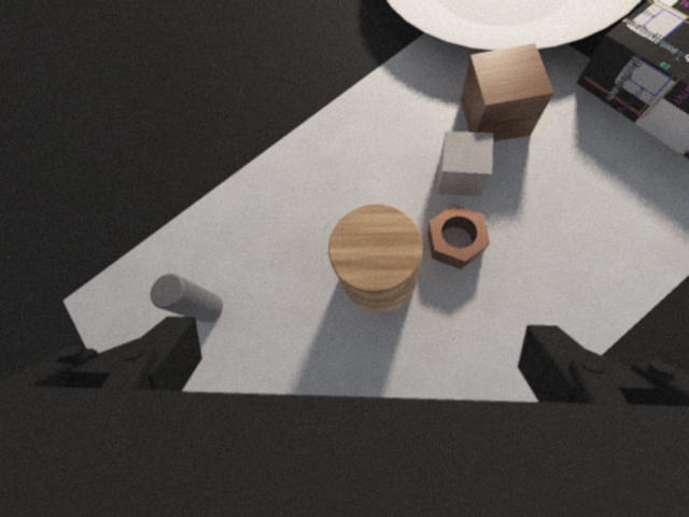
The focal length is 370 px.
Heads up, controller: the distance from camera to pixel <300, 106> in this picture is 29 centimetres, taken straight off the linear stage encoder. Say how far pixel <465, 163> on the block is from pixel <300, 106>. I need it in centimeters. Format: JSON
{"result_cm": 14}
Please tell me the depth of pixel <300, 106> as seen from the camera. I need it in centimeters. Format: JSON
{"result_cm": 29}
